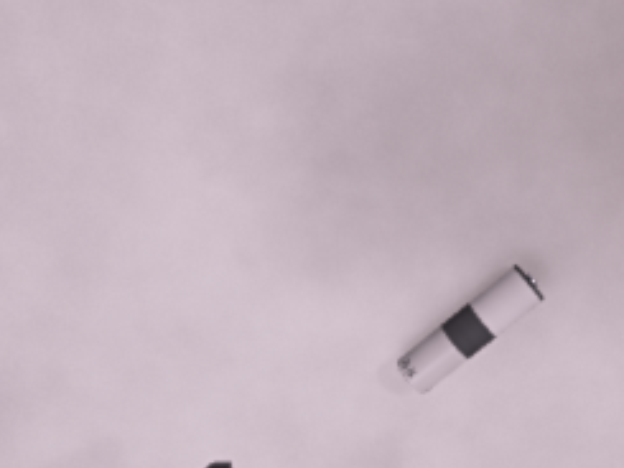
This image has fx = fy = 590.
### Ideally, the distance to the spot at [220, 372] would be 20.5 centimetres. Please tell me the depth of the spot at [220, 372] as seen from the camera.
20 centimetres

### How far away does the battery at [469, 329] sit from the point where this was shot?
17.5 centimetres

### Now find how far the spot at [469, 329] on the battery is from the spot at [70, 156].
12.7 centimetres

